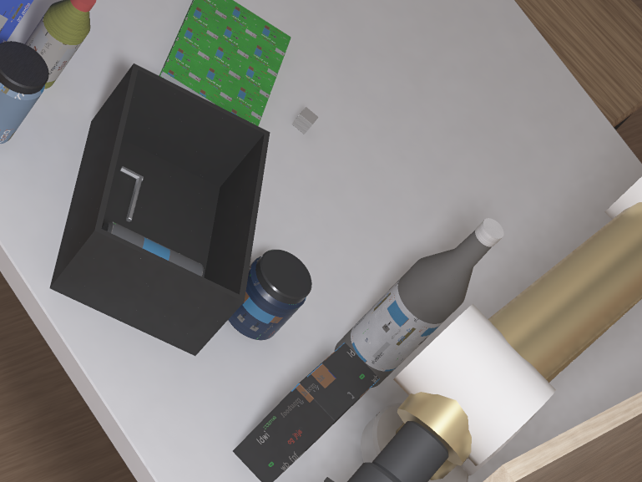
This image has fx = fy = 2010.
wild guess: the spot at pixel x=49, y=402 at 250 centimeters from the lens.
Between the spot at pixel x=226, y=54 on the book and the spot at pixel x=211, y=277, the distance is 43 centimeters.
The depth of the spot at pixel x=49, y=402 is 313 centimeters.
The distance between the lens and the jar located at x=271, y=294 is 245 centimeters.
